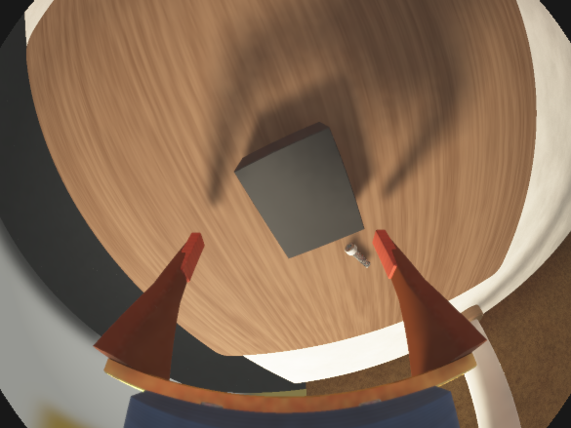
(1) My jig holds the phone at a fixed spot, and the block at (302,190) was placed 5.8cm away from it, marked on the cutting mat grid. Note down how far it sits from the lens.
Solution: 5.8cm
